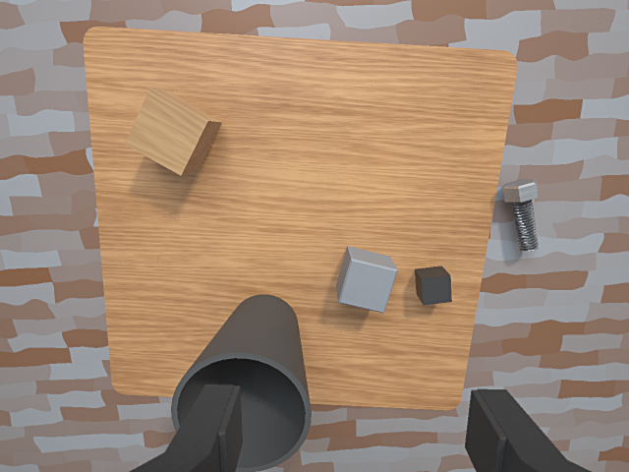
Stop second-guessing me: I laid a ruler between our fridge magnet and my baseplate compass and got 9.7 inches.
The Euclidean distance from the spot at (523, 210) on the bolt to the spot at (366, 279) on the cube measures 4.4 inches.
